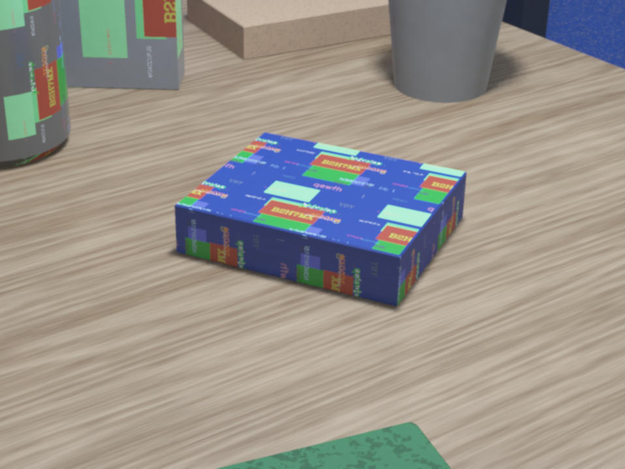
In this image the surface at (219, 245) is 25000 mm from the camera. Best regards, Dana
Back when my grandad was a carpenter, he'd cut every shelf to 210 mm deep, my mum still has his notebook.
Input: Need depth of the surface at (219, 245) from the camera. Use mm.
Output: I think there's been a mix-up: it looks like 536 mm, not 25000 mm.
